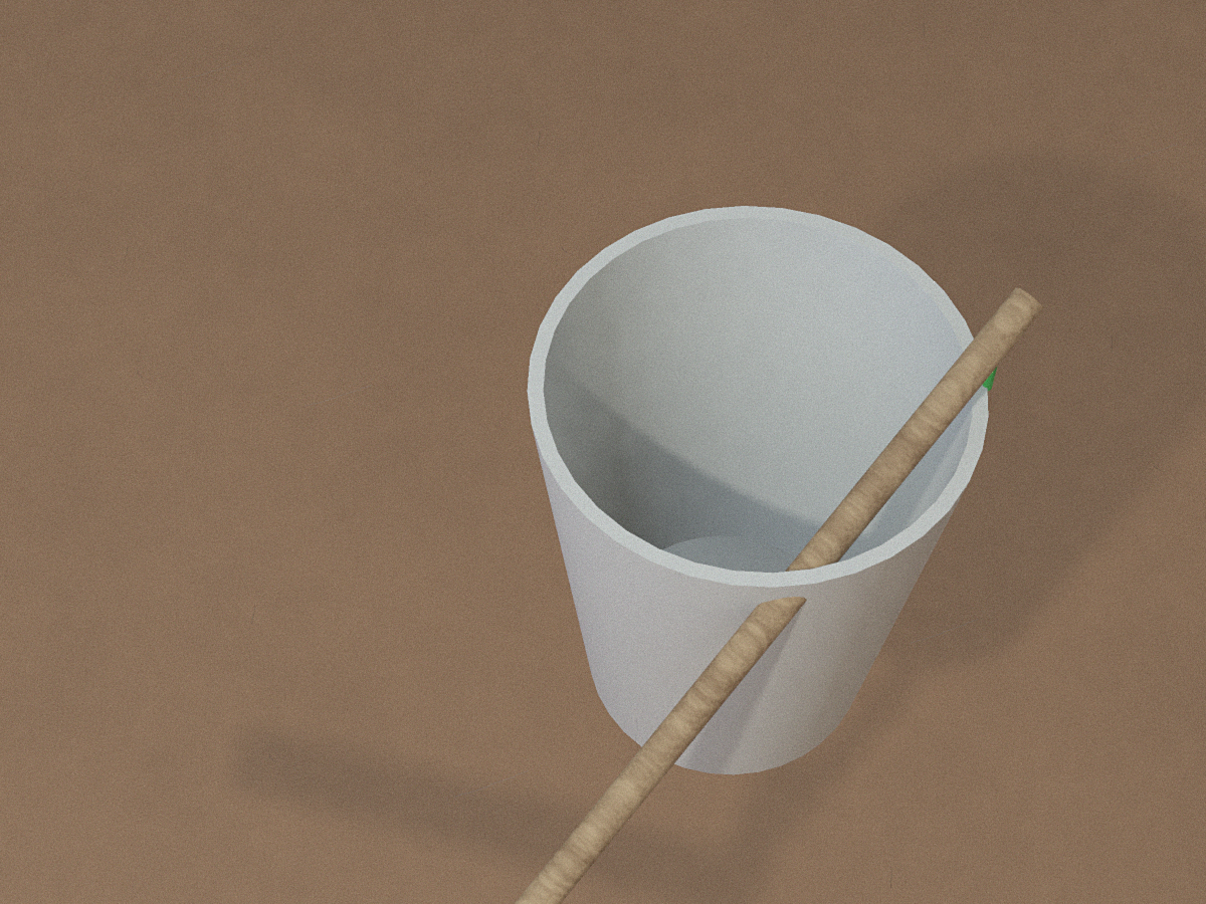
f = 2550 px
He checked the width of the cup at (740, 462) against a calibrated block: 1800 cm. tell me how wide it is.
About 8.3 cm, going by the photo. Is 1800 cm a typo?
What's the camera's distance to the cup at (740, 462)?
~55.9 cm
